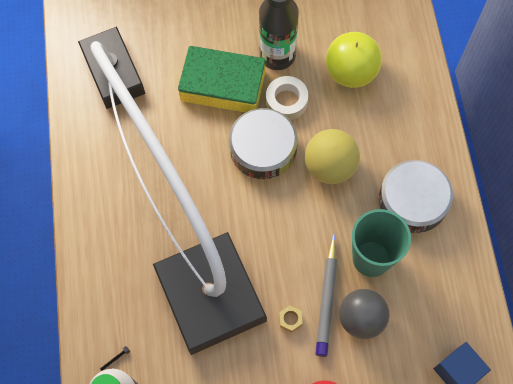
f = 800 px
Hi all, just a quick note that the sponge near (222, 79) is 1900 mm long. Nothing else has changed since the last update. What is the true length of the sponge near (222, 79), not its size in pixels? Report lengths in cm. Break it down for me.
1900 mm can't be right, so I'll go by the picture.
Depth ≈ 100.7 cm
Endpoints: (182, 72), (262, 86)
Size in the image = √((262 − 182)² + (86 − 72)²) = 81 px
Physical size = depth × size in the image / focal length = 100.7 × 81 / 800 = 10.2 cm
